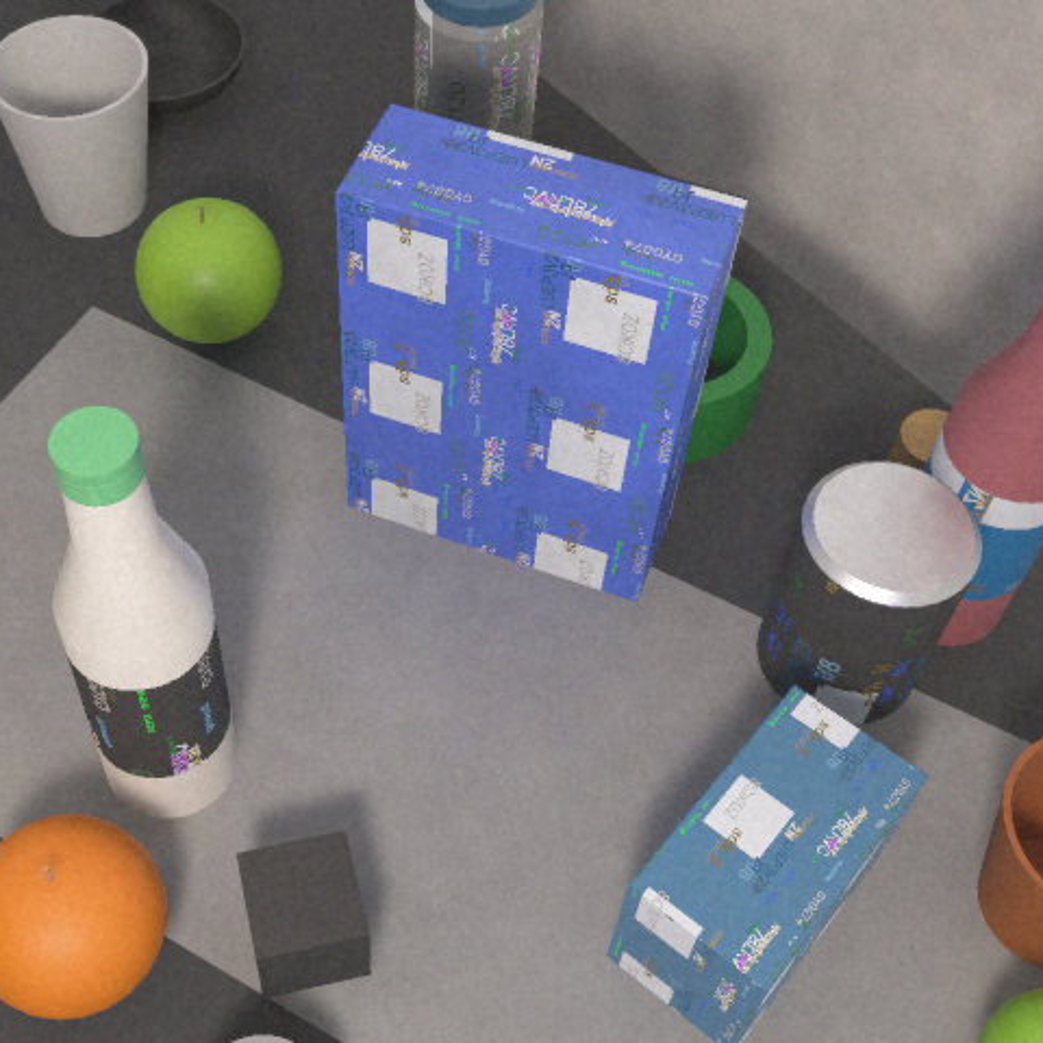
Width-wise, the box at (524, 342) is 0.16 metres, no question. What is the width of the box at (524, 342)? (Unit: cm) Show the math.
Actual size = 16.0 cm, as given
There's nothing to calculate: the width is 16.0 cm.
